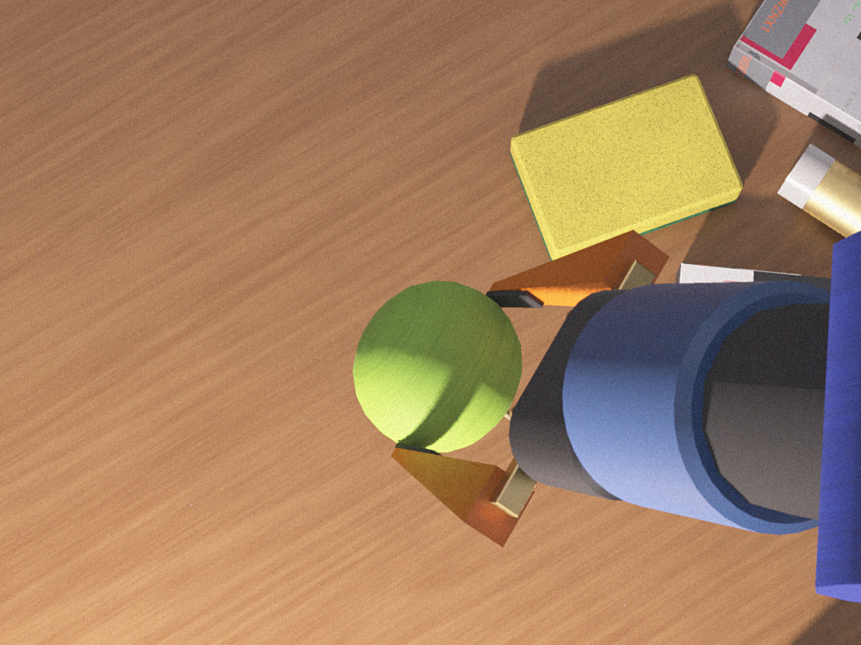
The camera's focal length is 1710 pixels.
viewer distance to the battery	37.1 inches
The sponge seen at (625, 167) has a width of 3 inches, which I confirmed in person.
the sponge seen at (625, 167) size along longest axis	4.5 inches
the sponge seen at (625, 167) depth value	37.4 inches
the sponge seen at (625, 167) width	3 inches
